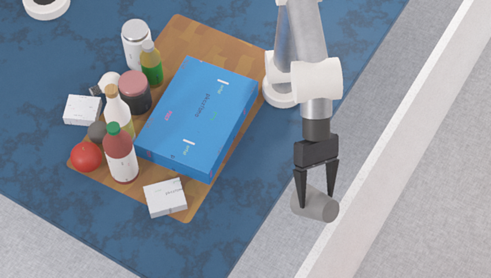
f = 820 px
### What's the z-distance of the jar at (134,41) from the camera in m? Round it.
2

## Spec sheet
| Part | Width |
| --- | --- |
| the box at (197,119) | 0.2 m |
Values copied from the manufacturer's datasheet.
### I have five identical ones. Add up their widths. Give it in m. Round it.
1

